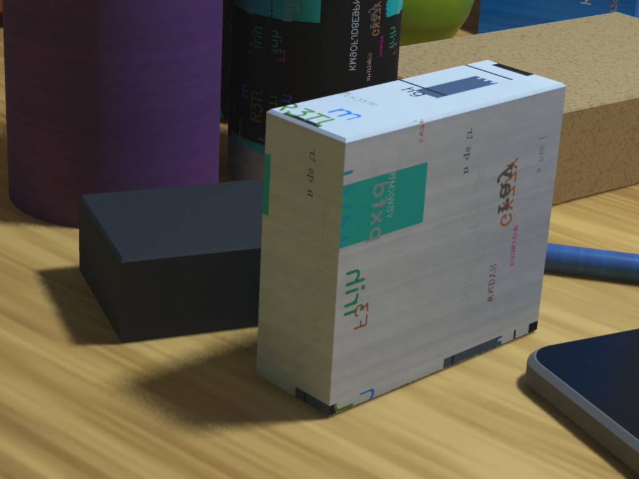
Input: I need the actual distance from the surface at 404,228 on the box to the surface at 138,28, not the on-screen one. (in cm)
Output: 12.7 cm
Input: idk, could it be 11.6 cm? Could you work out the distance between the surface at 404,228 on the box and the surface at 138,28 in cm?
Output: 12.7 cm
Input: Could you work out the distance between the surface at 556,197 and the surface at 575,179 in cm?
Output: 1 cm
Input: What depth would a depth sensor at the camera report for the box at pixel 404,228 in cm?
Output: 35.7 cm
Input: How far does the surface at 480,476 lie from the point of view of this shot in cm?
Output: 33.9 cm
